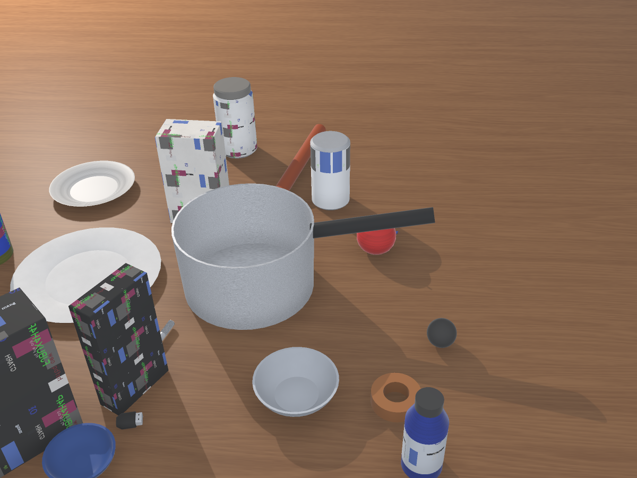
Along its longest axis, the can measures 0.133 metres.
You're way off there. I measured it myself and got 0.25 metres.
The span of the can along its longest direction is 0.25 metres.
